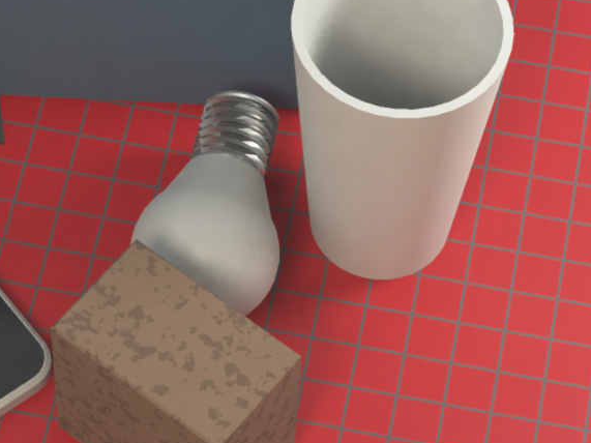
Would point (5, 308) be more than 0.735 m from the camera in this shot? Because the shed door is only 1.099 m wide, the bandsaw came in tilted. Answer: yes
